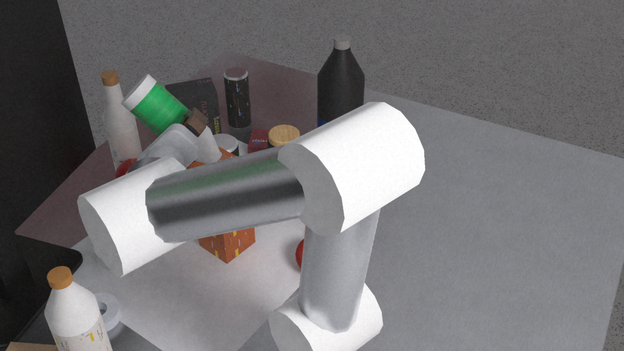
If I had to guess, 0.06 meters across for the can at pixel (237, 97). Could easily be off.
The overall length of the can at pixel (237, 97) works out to 0.14 meters.
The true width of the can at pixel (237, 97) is 0.05 meters.
